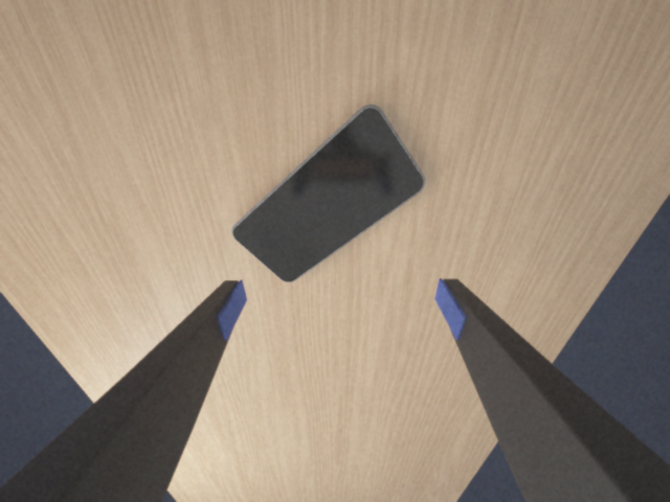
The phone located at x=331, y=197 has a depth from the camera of 7.2 inches.
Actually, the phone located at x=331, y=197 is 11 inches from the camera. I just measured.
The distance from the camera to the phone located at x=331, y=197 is 11 inches.
